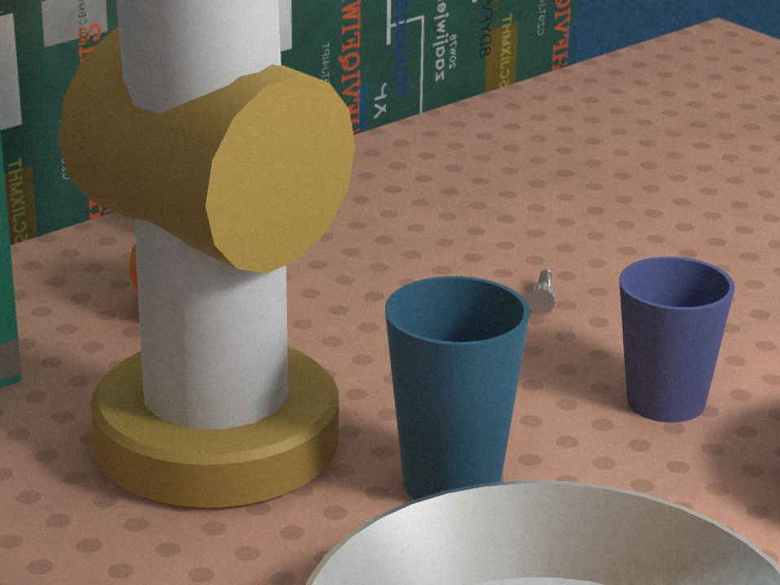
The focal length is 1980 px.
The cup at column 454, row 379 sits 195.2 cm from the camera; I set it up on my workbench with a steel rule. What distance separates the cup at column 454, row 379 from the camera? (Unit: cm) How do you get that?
Distance from the camera ≈ 195.2 cm (your figure)
Answer: 195.2 cm
